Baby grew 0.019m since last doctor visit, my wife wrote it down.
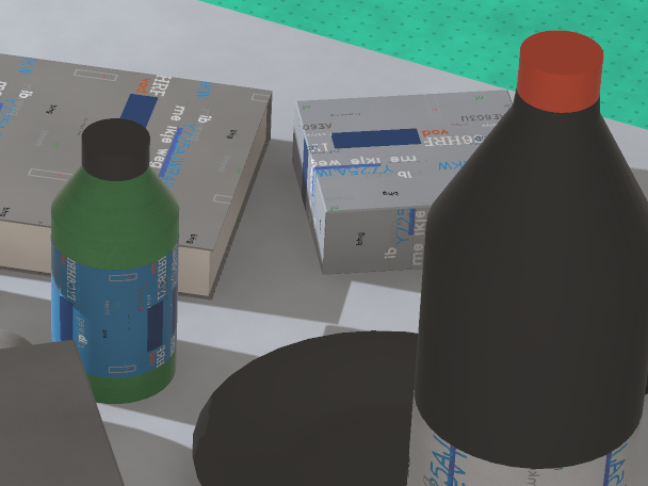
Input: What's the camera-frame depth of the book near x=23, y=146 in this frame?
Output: roughly 1.7m
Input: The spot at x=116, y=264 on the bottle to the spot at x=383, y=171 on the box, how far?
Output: roughly 0.19m
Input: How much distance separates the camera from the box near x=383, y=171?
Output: roughly 1.68m
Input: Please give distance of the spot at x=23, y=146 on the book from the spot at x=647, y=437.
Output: roughly 0.34m
